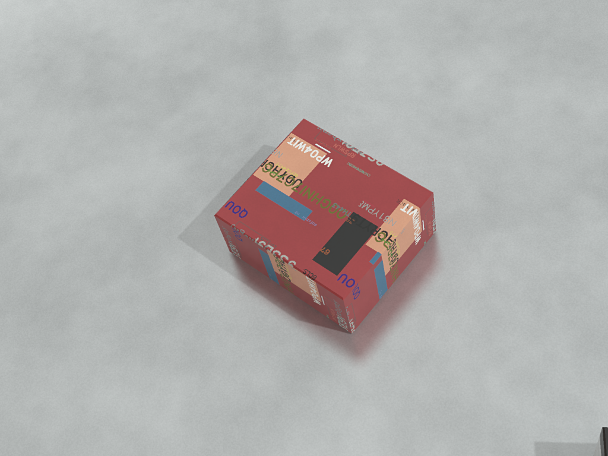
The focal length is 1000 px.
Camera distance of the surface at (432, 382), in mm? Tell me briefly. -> 468 millimeters.
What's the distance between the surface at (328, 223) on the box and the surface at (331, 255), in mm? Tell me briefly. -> approx 17 millimeters
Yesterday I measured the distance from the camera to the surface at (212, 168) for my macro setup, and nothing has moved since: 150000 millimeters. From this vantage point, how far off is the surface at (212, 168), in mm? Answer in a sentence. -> I think there's been a mix-up: it looks like 550 millimeters, not 150000 millimeters.
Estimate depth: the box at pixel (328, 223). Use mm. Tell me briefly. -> Approximately 476 millimeters.
